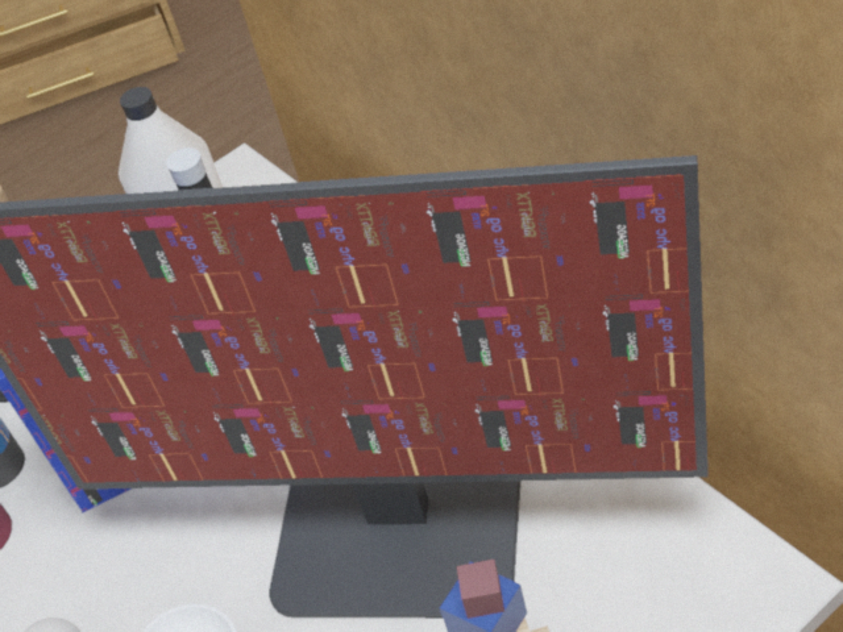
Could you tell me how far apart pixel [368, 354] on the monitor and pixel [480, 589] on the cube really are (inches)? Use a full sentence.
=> Measured in 3D, the distance from pixel [368, 354] on the monitor to pixel [480, 589] on the cube is 7.7 inches.
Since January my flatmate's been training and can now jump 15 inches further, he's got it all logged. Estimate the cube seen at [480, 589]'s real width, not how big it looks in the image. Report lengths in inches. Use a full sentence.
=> The true width of the cube seen at [480, 589] is 1.1 inches.
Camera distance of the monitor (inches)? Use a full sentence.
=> The monitor has a depth from the camera of 39.1 inches.
